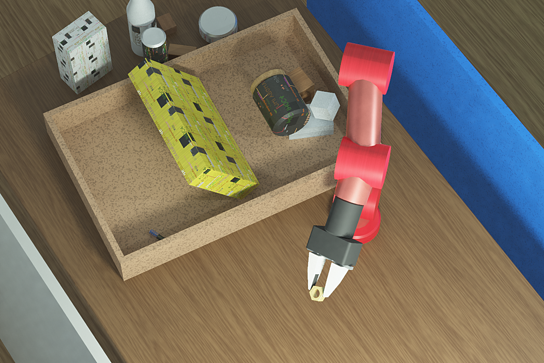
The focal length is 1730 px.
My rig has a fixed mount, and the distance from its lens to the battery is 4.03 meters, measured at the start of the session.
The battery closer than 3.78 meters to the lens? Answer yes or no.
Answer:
No
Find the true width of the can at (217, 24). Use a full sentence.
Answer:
The can at (217, 24) measures 0.1 meters across.
